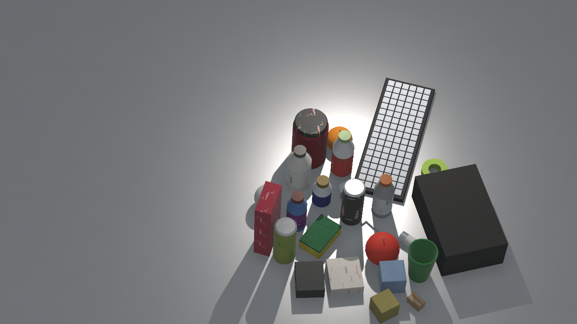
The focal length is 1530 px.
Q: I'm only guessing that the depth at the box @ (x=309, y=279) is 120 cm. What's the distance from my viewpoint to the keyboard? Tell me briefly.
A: Around 383 cm.
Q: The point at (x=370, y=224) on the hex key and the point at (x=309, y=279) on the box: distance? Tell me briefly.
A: 23 cm
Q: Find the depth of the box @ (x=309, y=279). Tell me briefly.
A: Around 356 cm.
